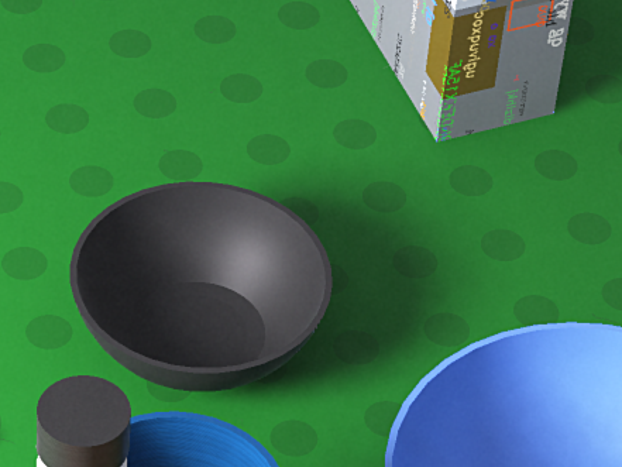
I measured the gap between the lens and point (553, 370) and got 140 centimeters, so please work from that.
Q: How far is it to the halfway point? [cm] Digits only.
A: 70
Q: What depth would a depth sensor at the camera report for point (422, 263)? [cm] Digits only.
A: 149
